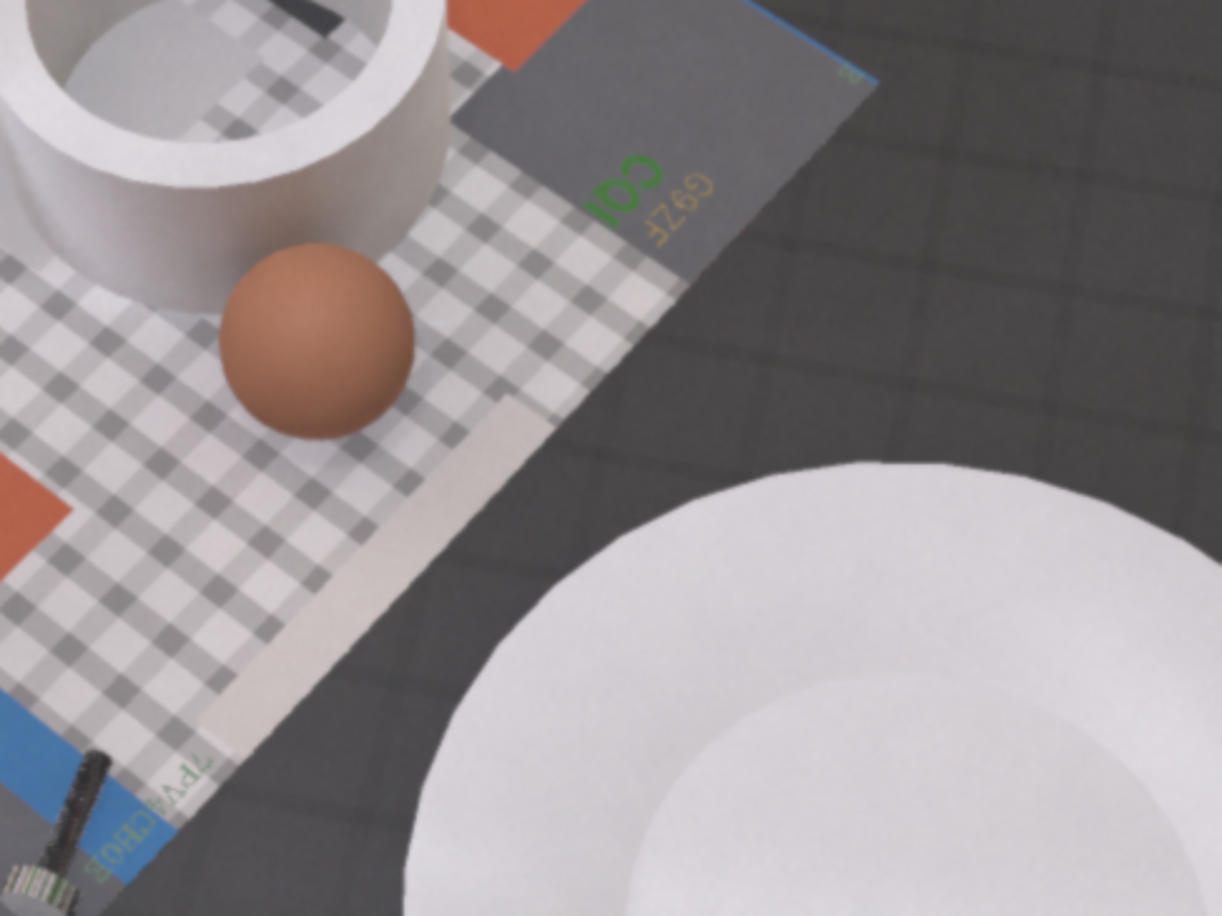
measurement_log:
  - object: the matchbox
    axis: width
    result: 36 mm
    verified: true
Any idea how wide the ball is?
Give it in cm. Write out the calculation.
Depth ~ 68.2 cm
Edge pixels: (248, 411), (385, 274)
Span in the image = sqrt((385 - 248)**2 + (411 - 274)**2) = 194 px
Focal length ~ 3430 px
Physical span = depth * span in the image / focal length = 68.2 * 194 / 3430 = 3.9 cm
